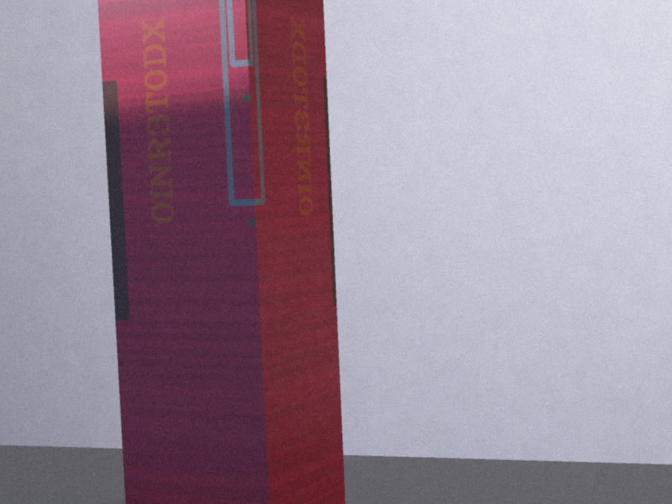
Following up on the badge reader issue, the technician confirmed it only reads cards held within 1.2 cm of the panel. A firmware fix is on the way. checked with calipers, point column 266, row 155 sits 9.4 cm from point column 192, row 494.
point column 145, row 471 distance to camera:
34.8 cm
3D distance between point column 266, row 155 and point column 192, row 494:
9.4 cm
